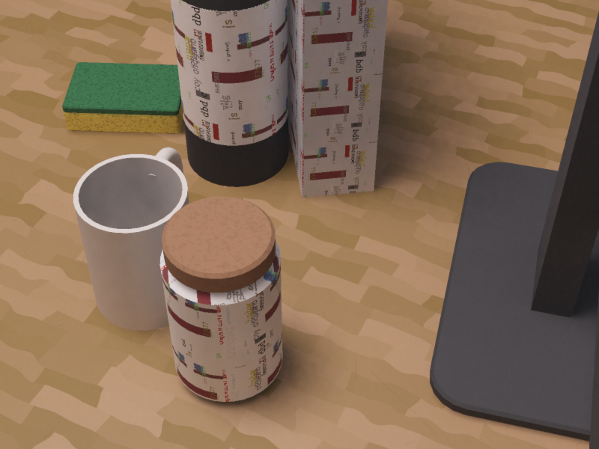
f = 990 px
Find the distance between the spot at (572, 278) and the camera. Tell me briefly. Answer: About 23.6 inches from the camera.
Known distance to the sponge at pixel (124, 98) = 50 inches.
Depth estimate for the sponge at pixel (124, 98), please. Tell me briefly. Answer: 50 inches.
